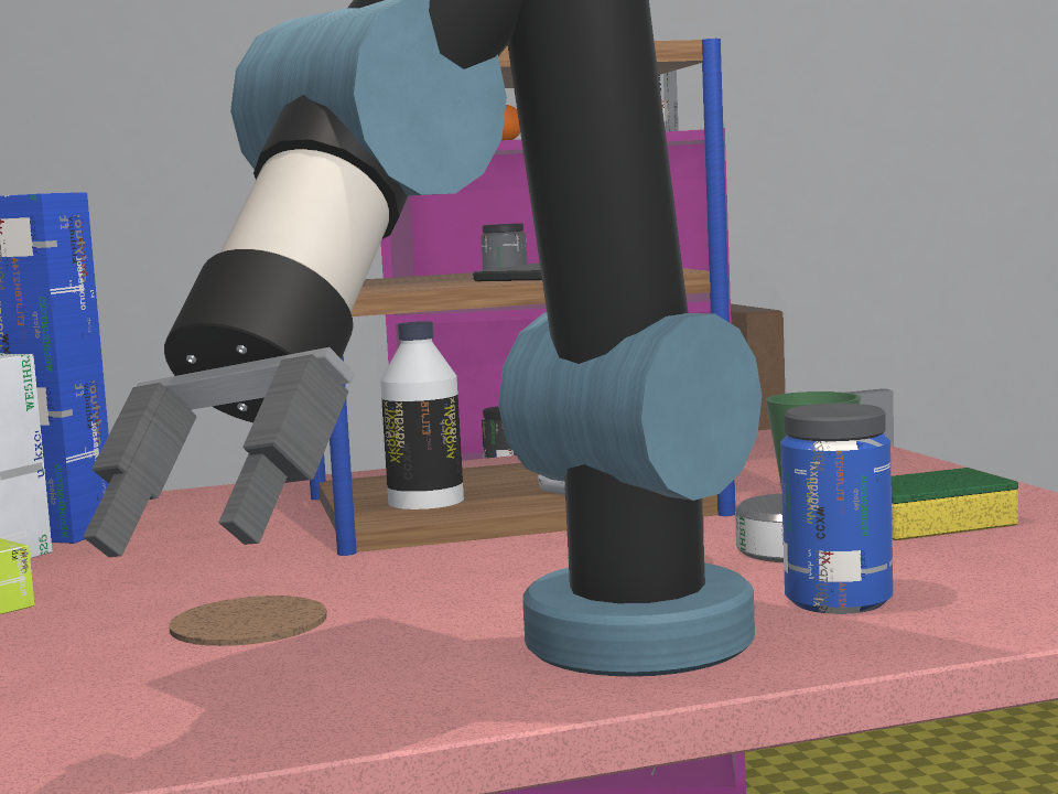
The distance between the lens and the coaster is 97.6 centimetres.
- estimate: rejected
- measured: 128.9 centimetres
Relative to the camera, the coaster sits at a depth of 128.9 centimetres.
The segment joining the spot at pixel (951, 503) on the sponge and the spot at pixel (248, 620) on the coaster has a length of 69.6 centimetres.
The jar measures 8.8 centimetres across.
